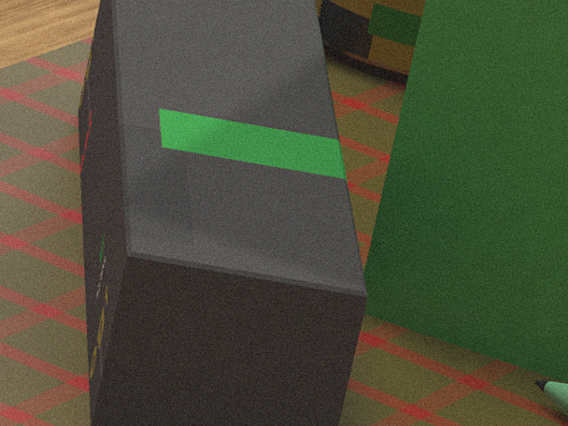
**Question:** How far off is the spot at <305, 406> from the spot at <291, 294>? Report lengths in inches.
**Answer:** 1 inch.

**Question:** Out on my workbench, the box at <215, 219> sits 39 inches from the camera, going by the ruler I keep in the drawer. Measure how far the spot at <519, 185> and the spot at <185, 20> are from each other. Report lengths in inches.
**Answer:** 4 inches.

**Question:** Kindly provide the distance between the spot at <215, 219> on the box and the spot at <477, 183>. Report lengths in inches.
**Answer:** 3 inches.

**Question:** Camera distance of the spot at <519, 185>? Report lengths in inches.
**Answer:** 41 inches.

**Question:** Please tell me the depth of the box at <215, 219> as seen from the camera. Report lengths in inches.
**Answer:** 39 inches.

